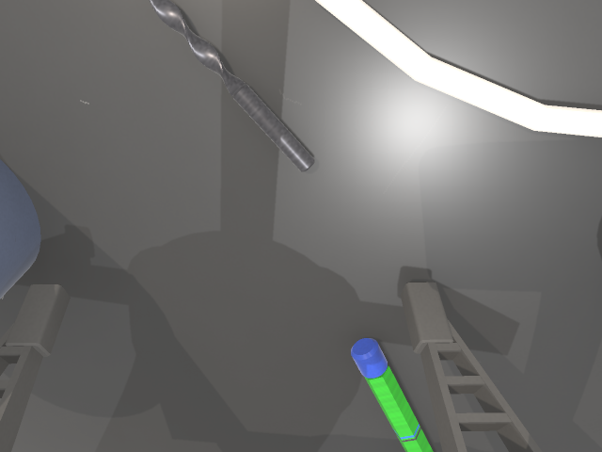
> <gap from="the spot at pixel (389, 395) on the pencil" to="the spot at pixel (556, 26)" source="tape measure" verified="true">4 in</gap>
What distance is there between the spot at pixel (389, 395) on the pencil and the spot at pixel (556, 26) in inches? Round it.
As the crow flies, the spot at pixel (389, 395) on the pencil to the spot at pixel (556, 26) is 4 in.
